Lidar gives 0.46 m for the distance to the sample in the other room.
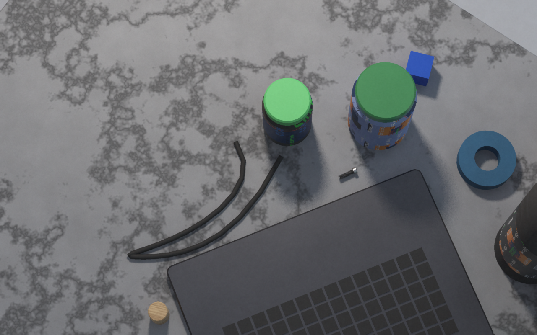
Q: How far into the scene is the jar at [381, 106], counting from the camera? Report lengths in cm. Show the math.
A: Real size: about 7.5 cm
Opposite edges: (351, 97), (412, 114)
Apparent size = sqrt((412 - 351)^2 + (114 - 97)^2) = 63 px
Focal length: about 1290 px
Depth = focal length * real size / apparent size = 1290 * 7.5 / 63 = 153.6 cm
